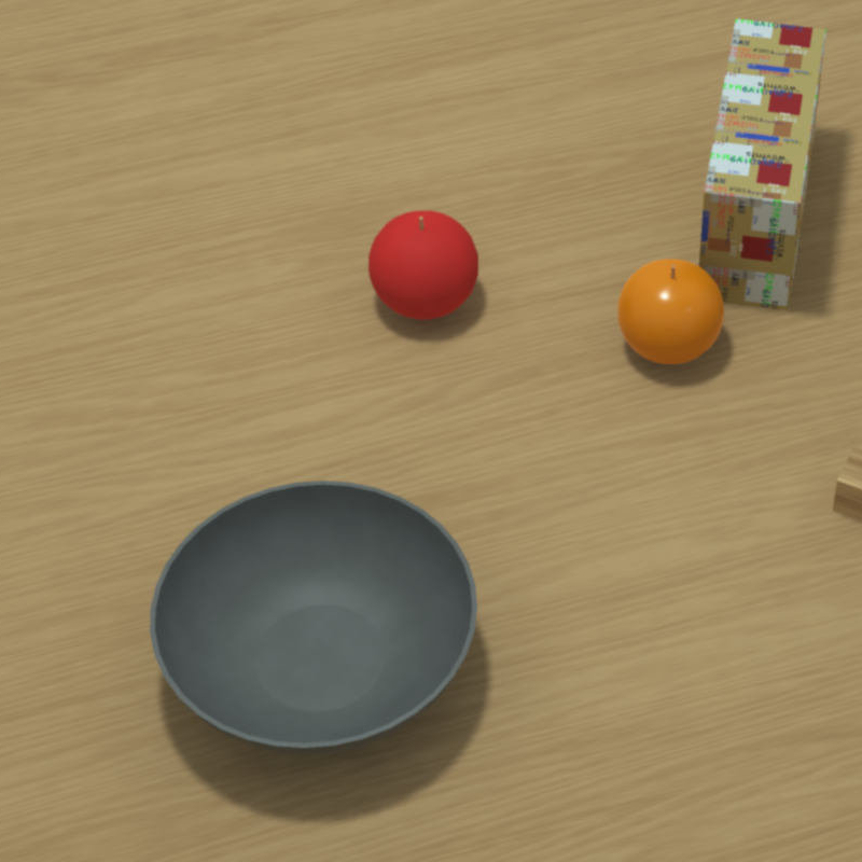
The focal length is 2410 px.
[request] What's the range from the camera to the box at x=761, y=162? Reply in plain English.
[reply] I'd estimate 1.56 metres.
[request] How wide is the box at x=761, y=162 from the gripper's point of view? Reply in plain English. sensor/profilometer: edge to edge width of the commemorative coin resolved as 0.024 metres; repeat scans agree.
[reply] I'd put it at 0.06 metres.
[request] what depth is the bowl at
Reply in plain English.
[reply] Its depth is about 1.45 metres.
